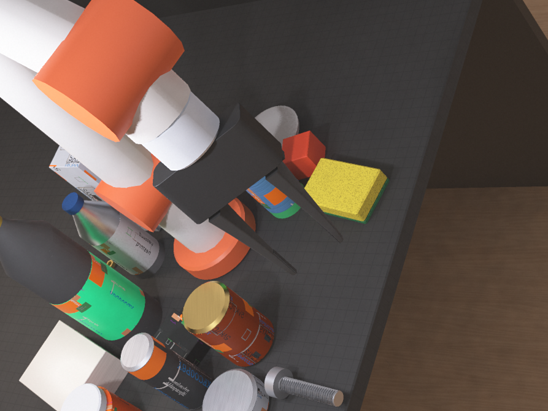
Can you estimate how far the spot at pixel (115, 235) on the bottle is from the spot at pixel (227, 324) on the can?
0.29 m.
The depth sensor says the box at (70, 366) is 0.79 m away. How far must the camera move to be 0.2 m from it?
0.59 m.
